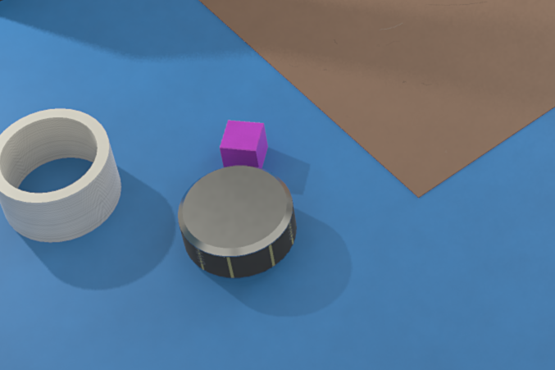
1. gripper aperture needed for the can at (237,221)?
3.2 inches
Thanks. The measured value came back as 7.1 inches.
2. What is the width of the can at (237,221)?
7.1 inches
